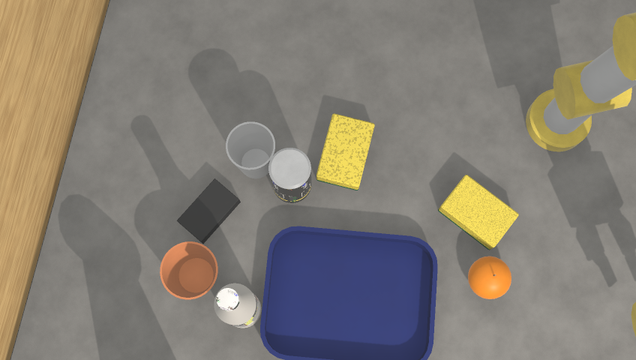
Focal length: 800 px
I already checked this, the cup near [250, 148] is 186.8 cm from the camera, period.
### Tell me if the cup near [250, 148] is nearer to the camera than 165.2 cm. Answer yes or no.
No

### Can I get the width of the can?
8.6 cm

